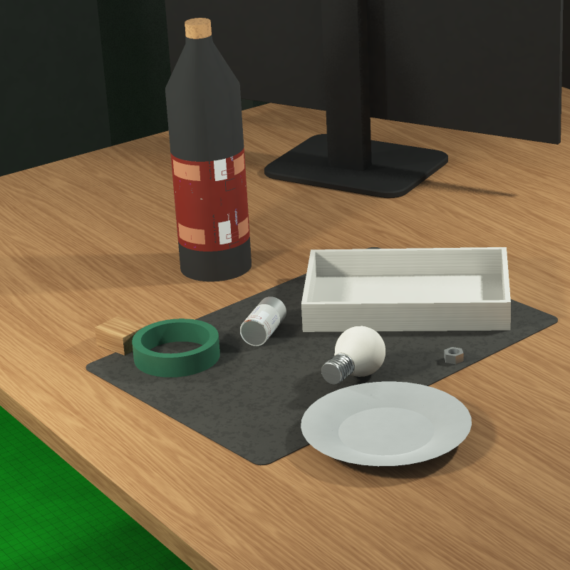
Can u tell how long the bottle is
0.32 m
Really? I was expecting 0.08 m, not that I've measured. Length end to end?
0.32 m
